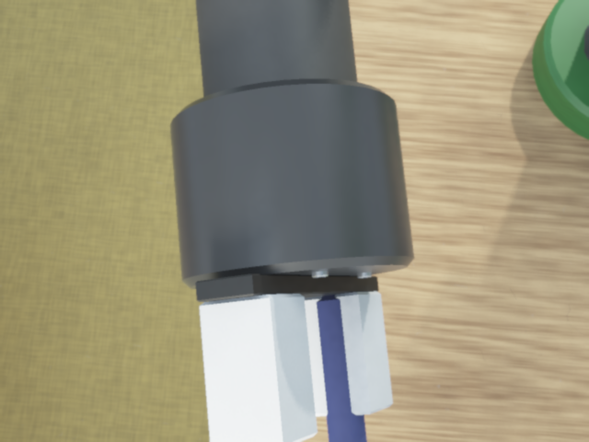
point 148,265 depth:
1317 mm.
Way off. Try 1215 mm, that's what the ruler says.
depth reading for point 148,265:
1215 mm.
